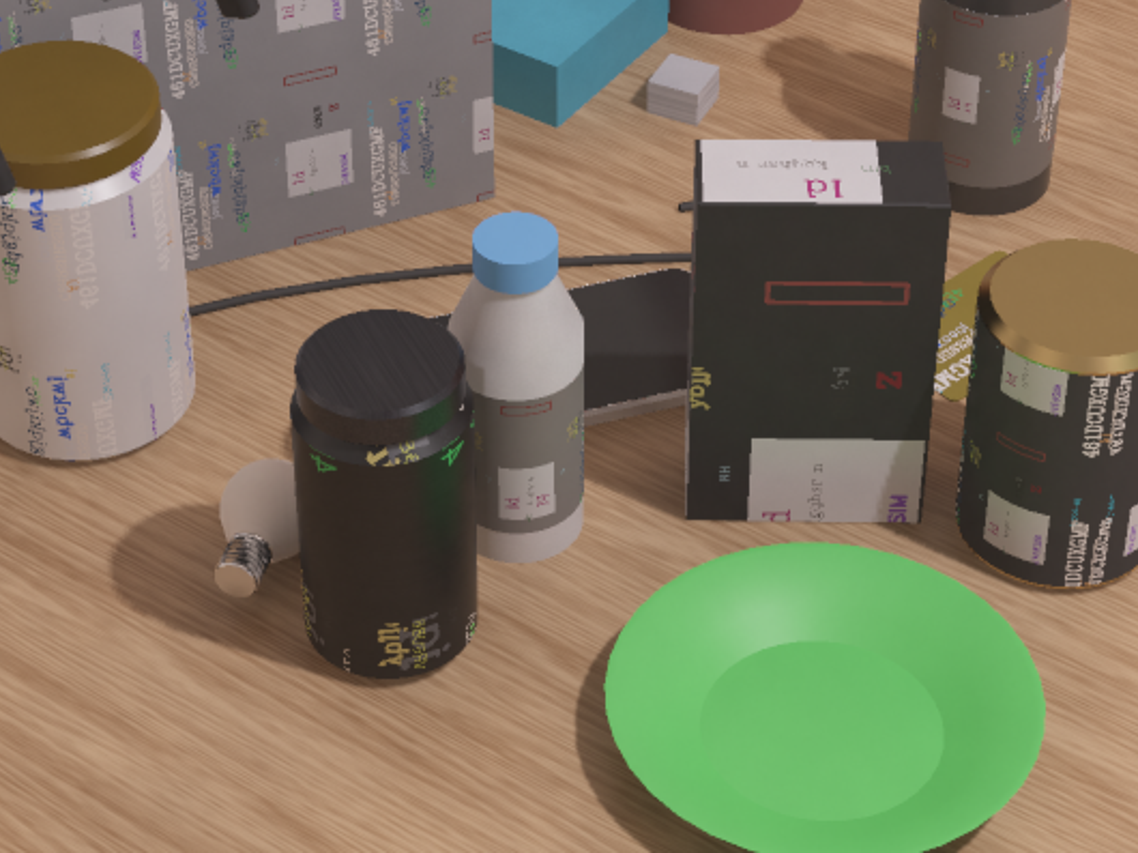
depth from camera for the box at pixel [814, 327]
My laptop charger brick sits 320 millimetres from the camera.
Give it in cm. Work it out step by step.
Physical span: about 8.8 cm
Edge pixels: (690, 326), (939, 334)
Span in the image = sqrt((939 - 690)^2 + (334 - 326)^2) = 249 px
Focal length: about 3090 px
Distance = focal length * physical span / span in the image = 3090 * 8.8 / 249 = 109.2 cm
